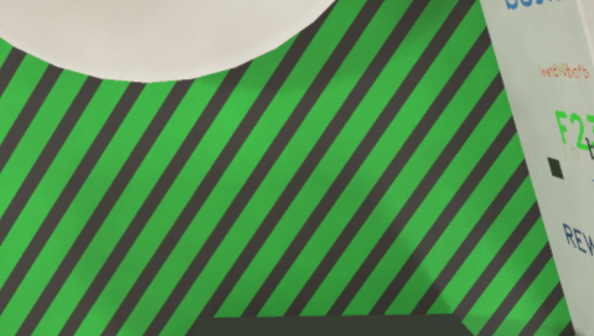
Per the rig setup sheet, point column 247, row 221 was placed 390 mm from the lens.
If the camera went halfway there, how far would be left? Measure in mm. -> 195 mm
